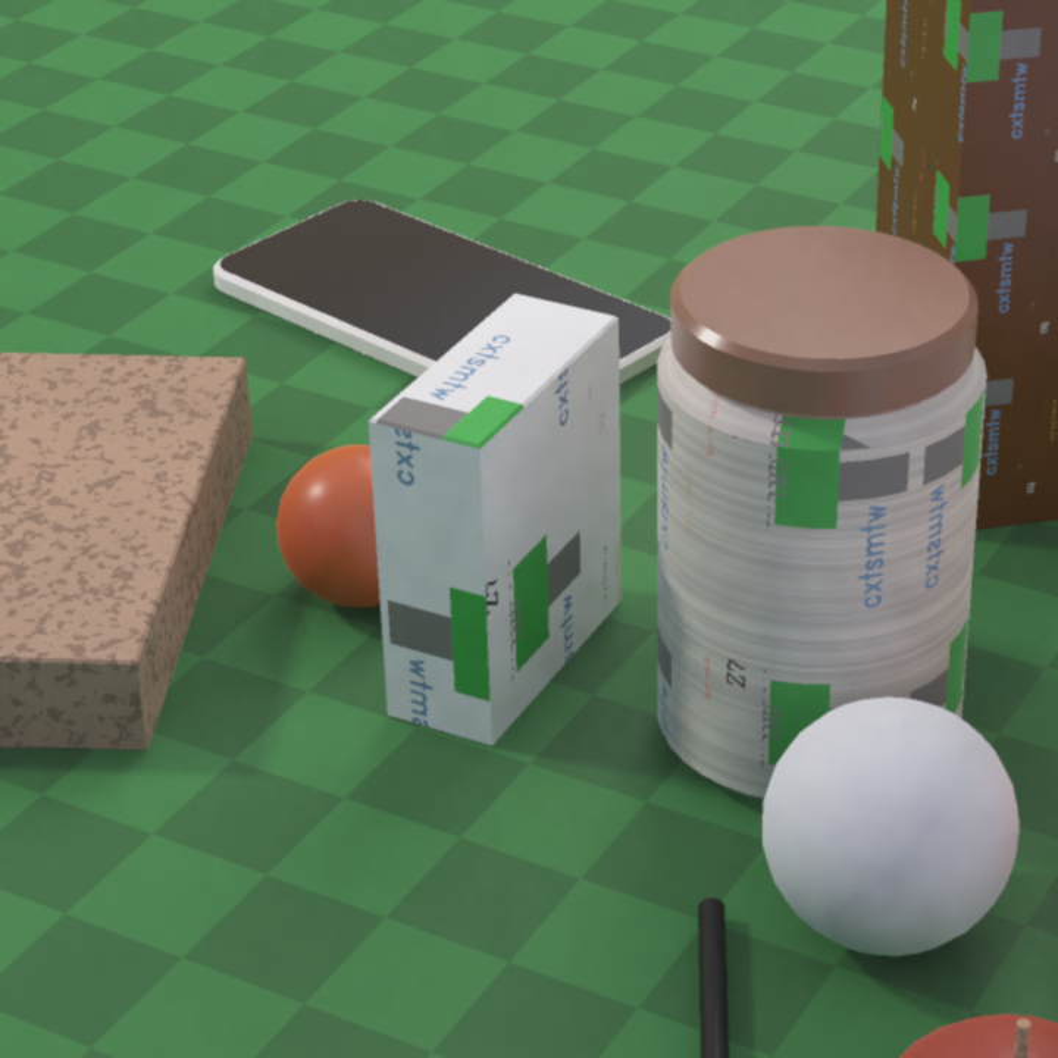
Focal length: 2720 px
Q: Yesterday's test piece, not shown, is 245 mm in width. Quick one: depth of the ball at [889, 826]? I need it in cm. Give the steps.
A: Actual size ≈ 5.5 cm
Opposite edges: (763, 826), (1019, 826)
Size in pixels = 1019 − 763 = 256 px
Distance from the camera = focal length × actual size / size in pixels = 2720 × 5.5 / 256 = 58.4 cm
